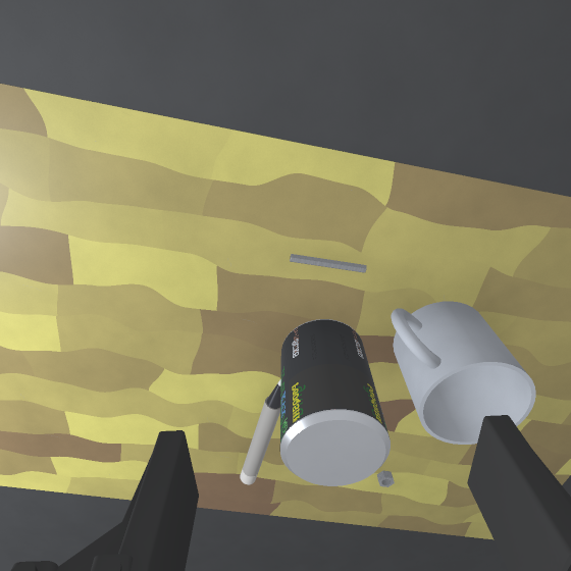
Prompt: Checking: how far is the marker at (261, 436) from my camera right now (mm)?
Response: 387 mm

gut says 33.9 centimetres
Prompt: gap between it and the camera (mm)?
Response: 387 mm

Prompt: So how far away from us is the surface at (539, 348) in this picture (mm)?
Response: 356 mm

